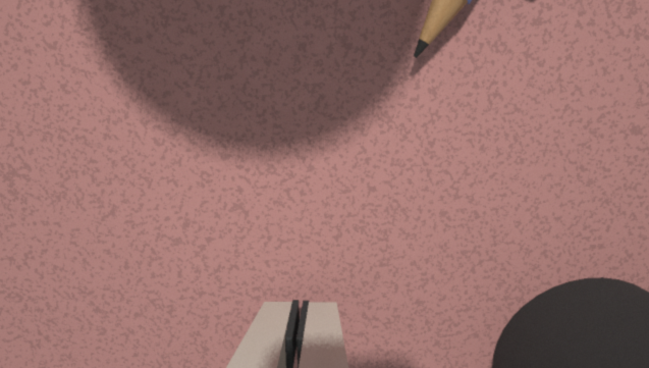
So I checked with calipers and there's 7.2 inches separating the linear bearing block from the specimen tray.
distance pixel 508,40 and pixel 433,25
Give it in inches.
Roughly 0.8 inches.
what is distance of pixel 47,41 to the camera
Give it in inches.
3.9 inches from the camera.
